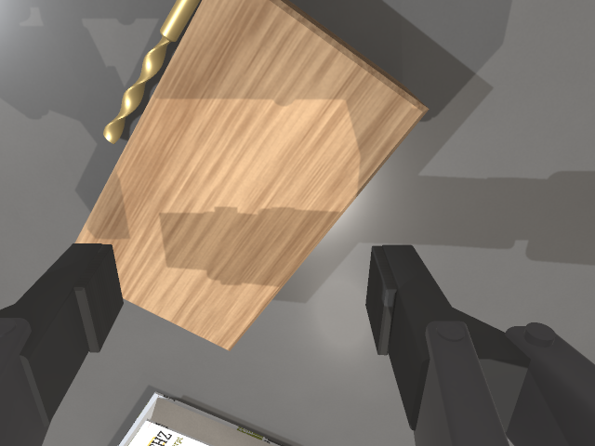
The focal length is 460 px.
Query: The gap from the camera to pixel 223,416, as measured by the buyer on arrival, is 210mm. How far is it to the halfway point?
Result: That comes to 105mm.
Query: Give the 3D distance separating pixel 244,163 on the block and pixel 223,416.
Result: Straight line: 139mm.
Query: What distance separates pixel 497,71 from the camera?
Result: It's 140mm away.
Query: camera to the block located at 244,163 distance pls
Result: 120mm.
